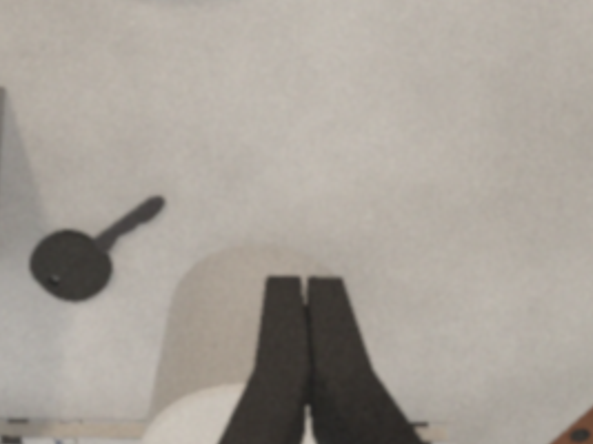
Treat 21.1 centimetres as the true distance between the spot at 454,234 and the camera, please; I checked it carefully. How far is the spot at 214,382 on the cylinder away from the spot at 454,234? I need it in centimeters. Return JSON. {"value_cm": 7.6}
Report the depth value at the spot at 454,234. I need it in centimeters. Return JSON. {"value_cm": 21.1}
